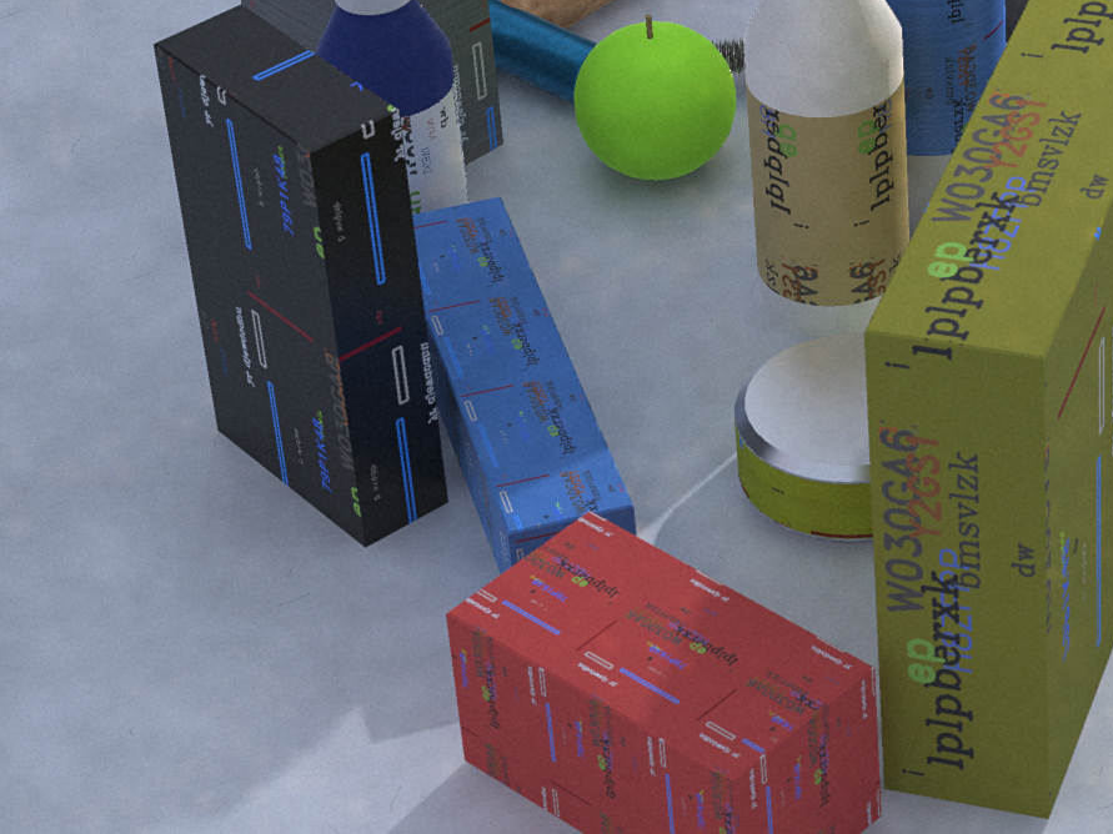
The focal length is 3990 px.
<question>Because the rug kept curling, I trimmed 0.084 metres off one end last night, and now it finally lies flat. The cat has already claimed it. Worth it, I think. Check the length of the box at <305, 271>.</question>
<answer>0.19 metres</answer>
